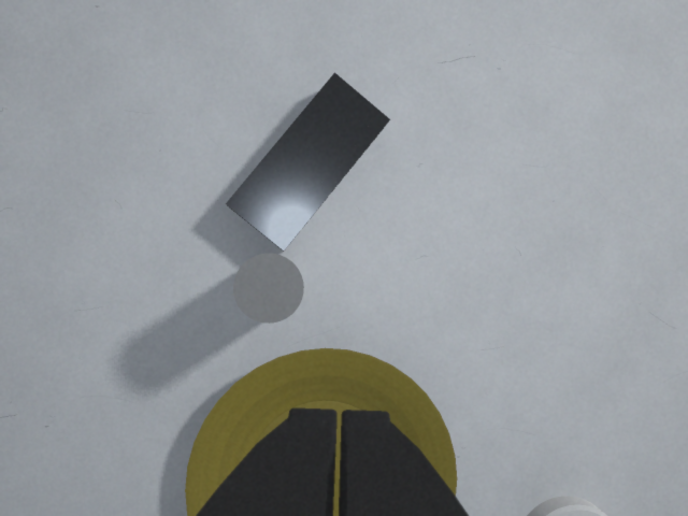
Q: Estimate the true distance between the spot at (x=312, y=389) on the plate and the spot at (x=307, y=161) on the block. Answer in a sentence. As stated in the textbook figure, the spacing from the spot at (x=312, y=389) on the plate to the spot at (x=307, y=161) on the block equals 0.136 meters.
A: Measured point to point, the spot at (x=312, y=389) on the plate and the spot at (x=307, y=161) on the block are 0.136 meters apart.
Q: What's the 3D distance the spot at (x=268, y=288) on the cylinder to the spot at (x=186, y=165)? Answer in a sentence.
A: Between the spot at (x=268, y=288) on the cylinder and the spot at (x=186, y=165), the distance is 0.11 meters.
